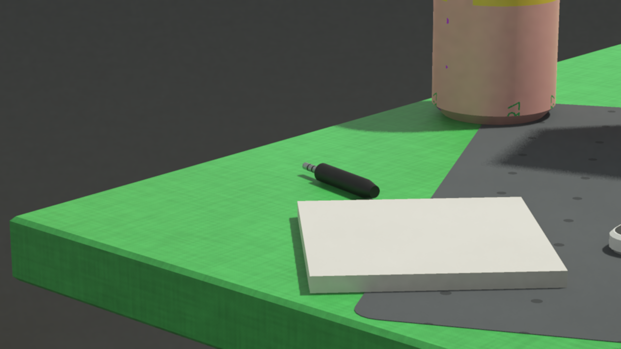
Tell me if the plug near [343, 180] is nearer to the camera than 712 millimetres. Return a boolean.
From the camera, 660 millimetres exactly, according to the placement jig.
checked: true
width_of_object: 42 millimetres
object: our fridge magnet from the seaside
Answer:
true
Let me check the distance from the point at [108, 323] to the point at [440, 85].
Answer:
1430 millimetres
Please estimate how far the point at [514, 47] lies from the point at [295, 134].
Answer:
I get 2360 millimetres.
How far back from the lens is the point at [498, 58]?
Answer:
Depth: 756 millimetres.
